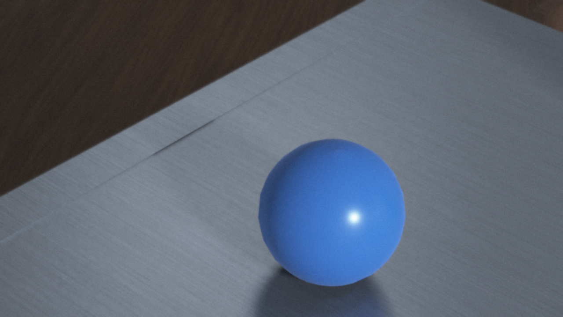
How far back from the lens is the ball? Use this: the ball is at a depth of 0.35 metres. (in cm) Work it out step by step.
Distance = 35.0 cm (from the question)
No estimate is needed, so the answer is 35.0 cm.
